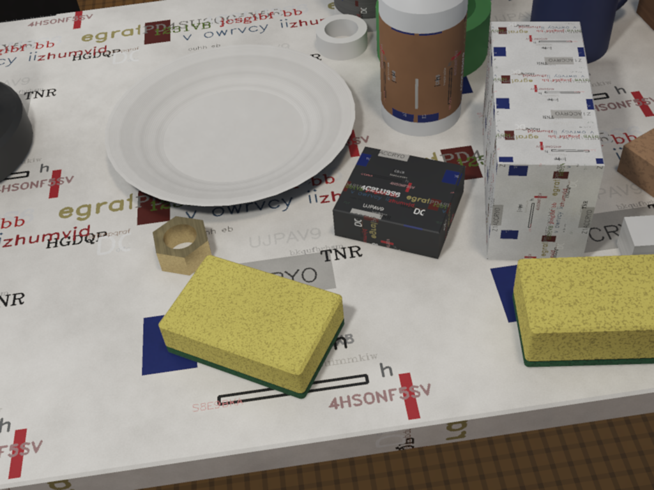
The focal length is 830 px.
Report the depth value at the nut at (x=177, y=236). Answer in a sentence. I'd estimate 632 millimetres.
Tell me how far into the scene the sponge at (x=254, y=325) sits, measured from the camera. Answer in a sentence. That's 542 millimetres.
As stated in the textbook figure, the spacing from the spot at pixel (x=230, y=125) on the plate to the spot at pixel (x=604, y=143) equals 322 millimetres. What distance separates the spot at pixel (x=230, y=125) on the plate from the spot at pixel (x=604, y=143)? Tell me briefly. 322 millimetres
